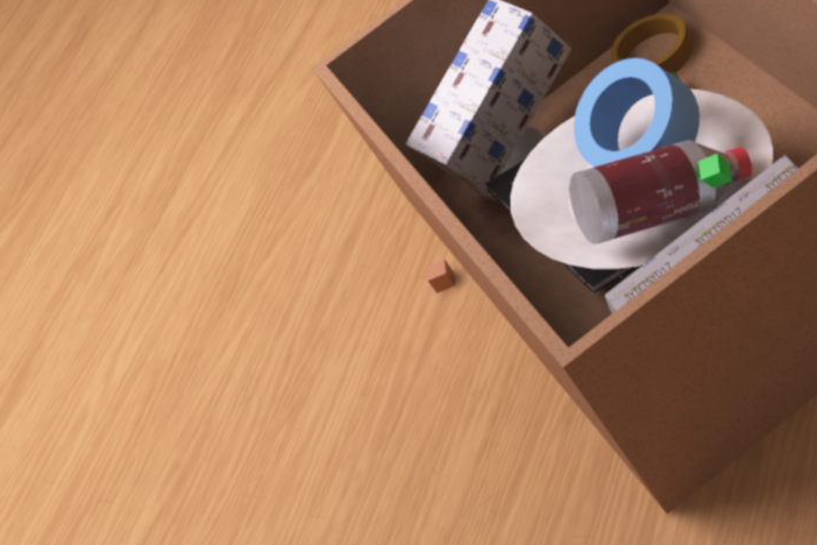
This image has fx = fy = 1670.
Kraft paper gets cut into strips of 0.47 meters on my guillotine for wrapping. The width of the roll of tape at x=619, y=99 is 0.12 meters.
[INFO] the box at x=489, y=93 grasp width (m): 0.11
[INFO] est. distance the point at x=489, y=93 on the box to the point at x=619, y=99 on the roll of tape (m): 0.17
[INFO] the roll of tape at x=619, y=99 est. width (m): 0.12
